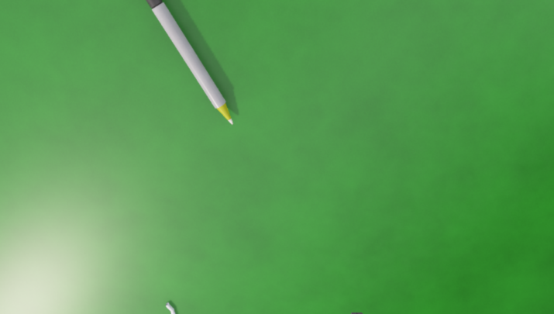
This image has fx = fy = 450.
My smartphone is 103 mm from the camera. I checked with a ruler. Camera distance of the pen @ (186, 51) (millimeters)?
310 mm
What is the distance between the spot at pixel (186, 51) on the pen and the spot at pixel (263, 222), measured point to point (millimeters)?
158 mm
